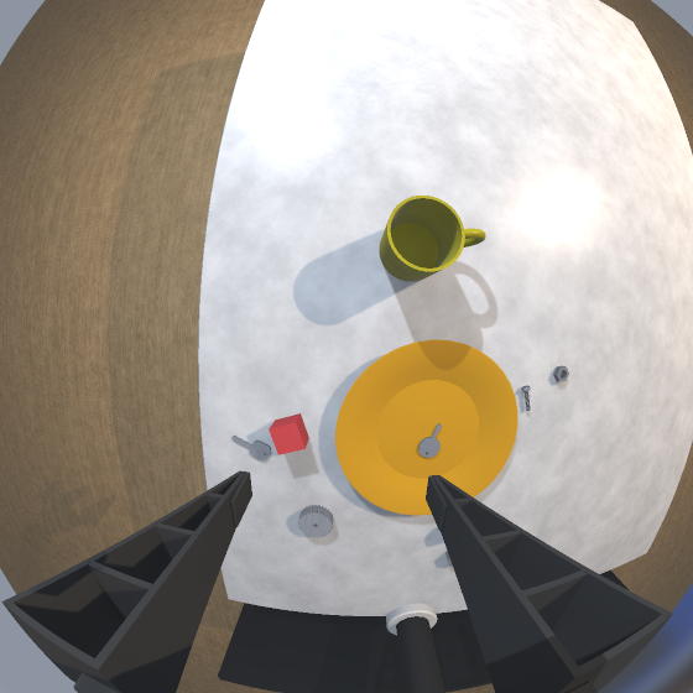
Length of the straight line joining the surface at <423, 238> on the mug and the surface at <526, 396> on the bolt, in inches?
Approx. 9.4 inches.
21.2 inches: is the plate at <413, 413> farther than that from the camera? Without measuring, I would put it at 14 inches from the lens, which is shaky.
No.
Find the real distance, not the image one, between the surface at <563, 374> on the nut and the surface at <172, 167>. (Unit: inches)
Approx. 56.6 inches.
